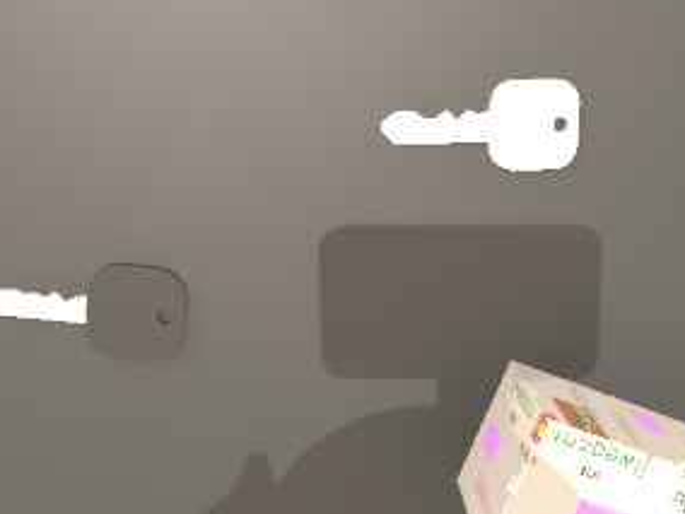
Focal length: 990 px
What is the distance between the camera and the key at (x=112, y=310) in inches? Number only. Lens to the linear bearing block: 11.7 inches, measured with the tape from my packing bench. 10.6
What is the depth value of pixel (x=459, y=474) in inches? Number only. 11.3
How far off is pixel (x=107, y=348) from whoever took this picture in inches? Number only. 10.7
